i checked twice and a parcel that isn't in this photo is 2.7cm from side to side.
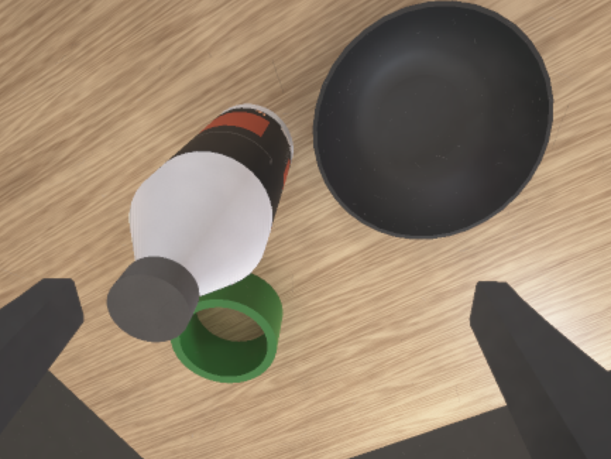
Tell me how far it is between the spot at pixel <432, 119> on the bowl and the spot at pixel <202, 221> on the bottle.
approximately 21.5cm
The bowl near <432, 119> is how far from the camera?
approximately 33.4cm
